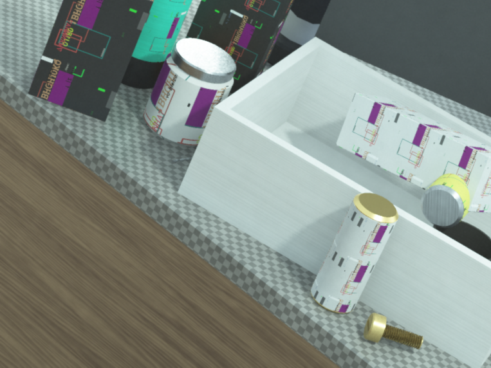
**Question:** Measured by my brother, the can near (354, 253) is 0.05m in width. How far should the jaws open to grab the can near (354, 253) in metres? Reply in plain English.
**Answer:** It's 0.05m.

